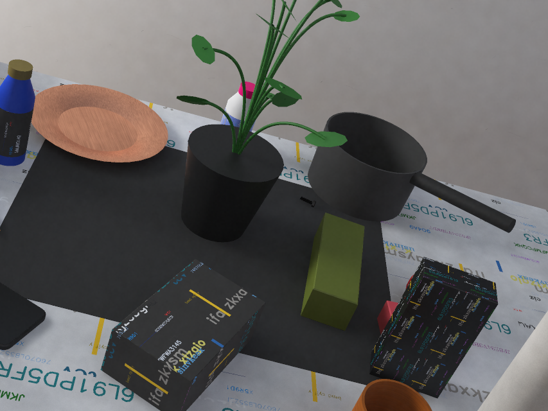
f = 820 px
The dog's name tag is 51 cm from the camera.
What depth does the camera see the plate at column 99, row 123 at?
roughly 125.6 cm

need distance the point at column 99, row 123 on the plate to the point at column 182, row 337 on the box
roughly 50.2 cm

